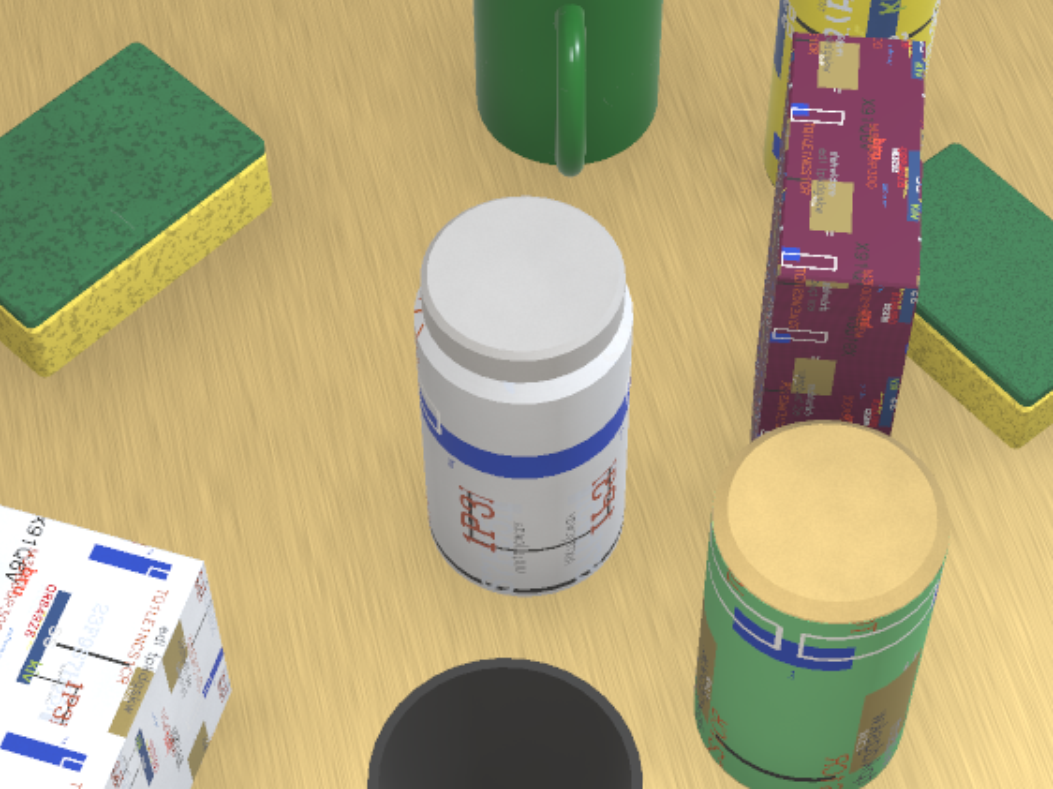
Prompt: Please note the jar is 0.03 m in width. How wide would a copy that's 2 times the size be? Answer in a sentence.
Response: Going by the figure you gave, it's 0.06 m.

